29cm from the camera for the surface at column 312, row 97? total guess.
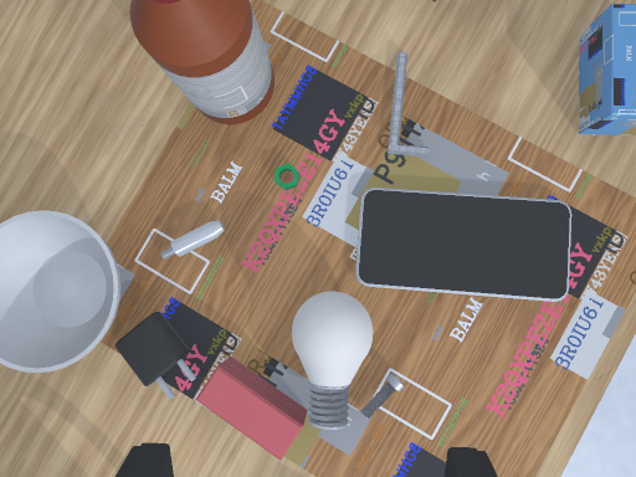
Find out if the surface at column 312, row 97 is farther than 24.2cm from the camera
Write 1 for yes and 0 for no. 1
